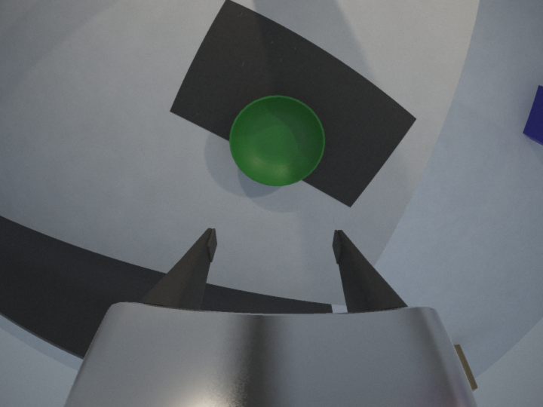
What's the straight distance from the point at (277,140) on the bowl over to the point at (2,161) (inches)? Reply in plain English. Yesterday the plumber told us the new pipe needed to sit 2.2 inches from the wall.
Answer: I'd say 29.5 inches.
